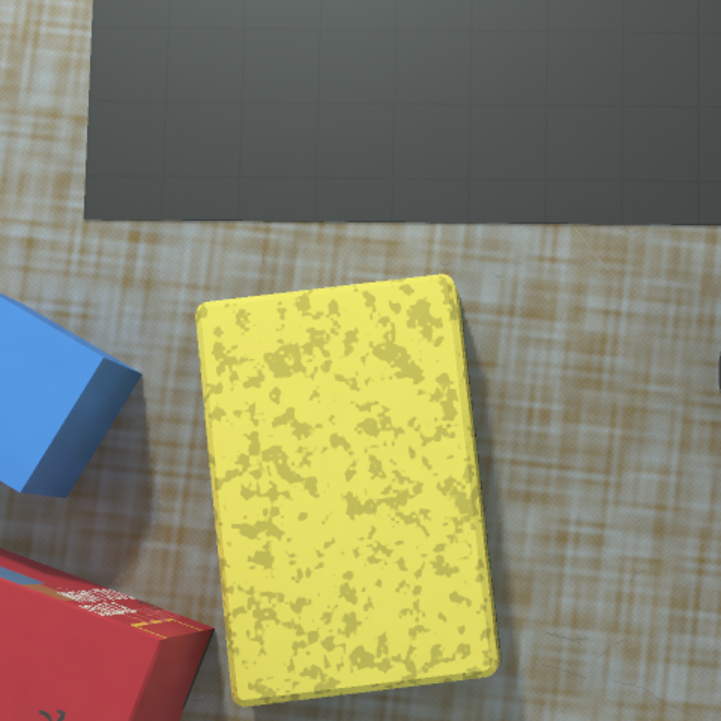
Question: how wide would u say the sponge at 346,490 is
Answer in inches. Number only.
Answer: 3

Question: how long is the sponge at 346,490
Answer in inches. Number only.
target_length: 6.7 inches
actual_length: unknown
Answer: 4.5

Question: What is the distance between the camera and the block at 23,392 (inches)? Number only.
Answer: 18.2

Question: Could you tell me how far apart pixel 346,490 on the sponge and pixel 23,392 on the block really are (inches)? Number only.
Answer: 3.6

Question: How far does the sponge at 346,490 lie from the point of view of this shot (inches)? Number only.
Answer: 18.7

